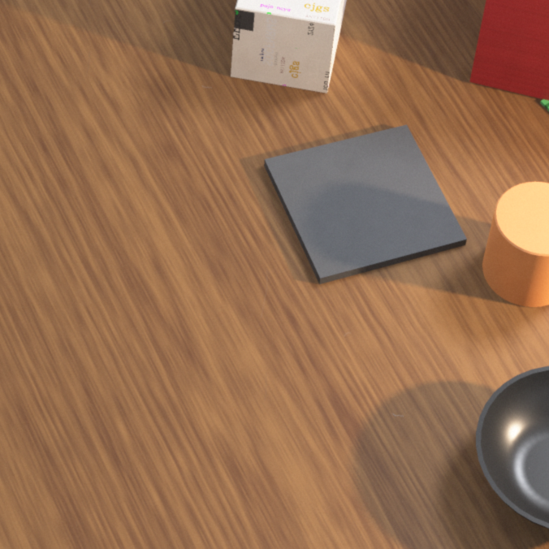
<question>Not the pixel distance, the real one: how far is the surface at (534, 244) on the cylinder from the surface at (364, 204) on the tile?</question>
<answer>0.13 m.</answer>
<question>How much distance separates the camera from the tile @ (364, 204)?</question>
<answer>1.35 m.</answer>
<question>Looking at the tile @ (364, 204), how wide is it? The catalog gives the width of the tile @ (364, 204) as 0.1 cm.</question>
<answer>I think there's been a mix-up: it looks like 0.1 m, not 0.1 cm.</answer>
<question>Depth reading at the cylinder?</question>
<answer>1.29 m.</answer>
